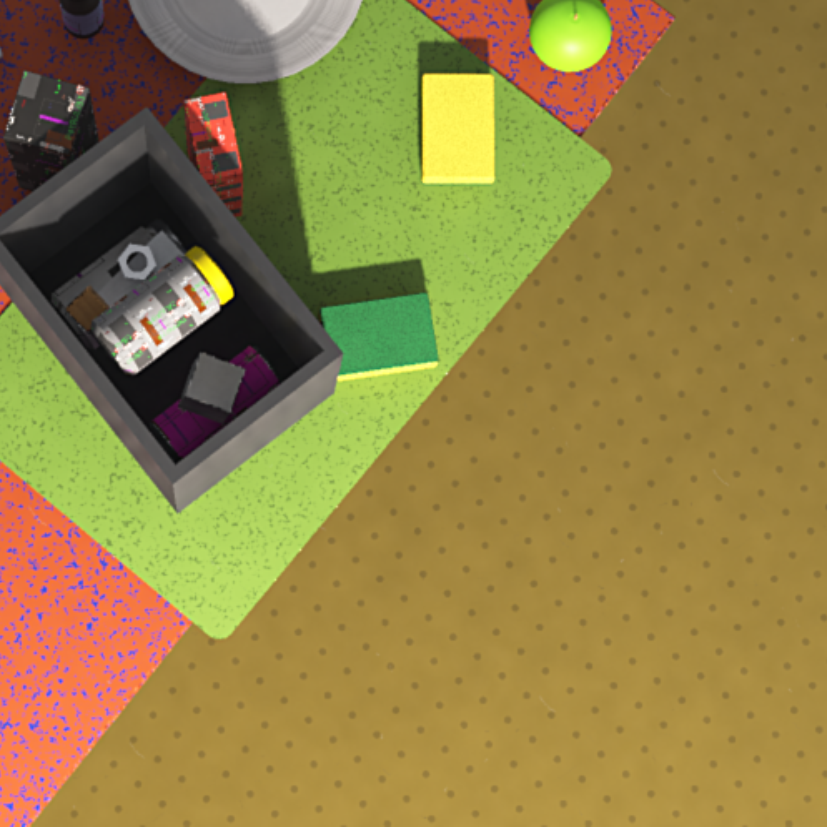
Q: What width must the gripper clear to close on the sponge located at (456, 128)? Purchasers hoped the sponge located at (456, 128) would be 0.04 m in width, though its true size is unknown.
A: Around 0.07 m, I'd say.
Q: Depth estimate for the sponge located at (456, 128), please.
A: Estimated at 2.68 m.
